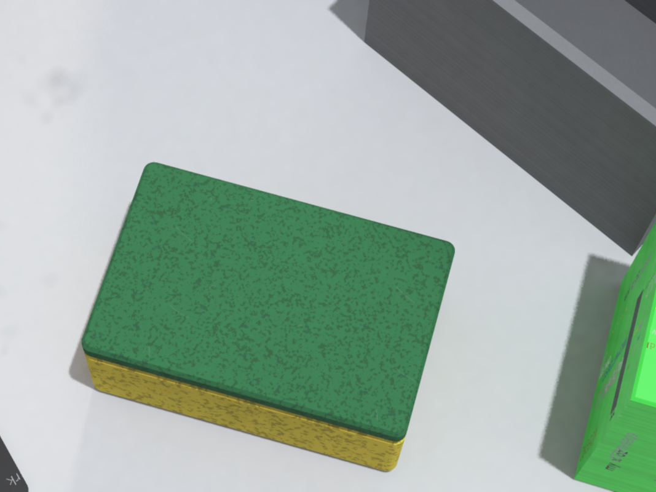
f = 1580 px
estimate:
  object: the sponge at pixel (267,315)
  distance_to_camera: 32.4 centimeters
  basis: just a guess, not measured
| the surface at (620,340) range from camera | 42.6 centimeters |
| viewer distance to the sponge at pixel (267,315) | 41.8 centimeters |
